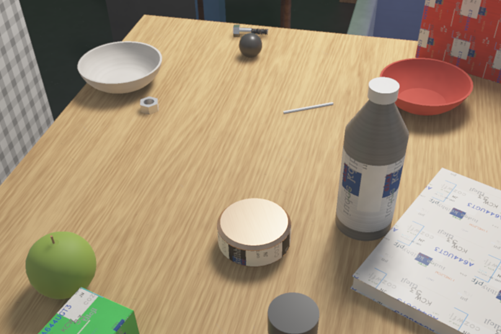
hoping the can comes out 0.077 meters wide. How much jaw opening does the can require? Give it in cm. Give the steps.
Distance from the camera ≈ 68.0 cm
Opposite edges: (217, 232), (290, 232)
Apparent size = 290 - 217 = 73 px
Focal length ≈ 610 px
Physical size = distance from the camera × apparent size / focal length = 68.0 × 73 / 610 = 8.1 cm
